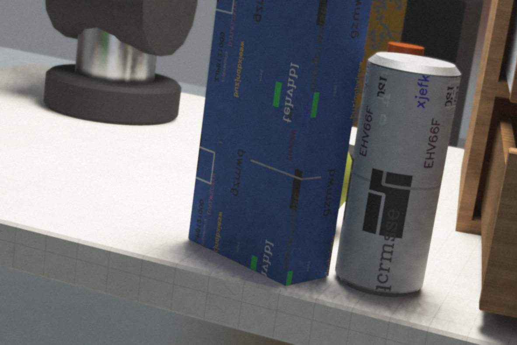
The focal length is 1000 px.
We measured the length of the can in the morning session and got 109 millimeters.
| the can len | 109 millimeters |
